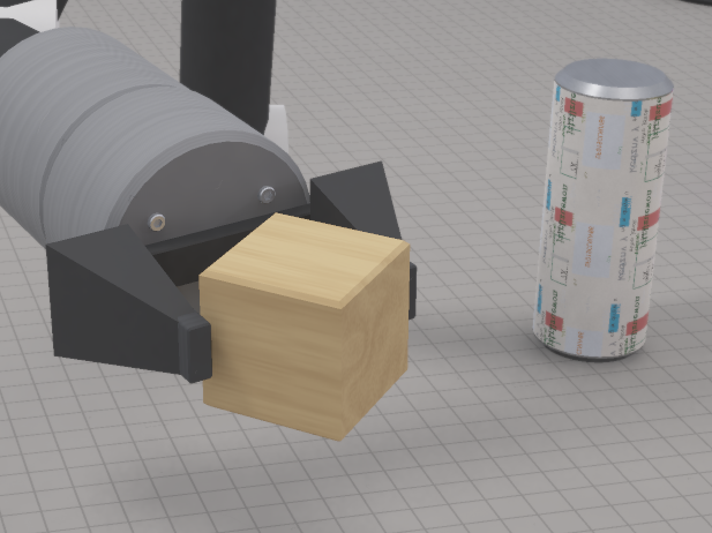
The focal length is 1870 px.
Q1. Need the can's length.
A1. 140 mm

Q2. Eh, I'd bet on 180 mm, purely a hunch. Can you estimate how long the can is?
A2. 140 mm

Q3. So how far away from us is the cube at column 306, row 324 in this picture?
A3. 450 mm

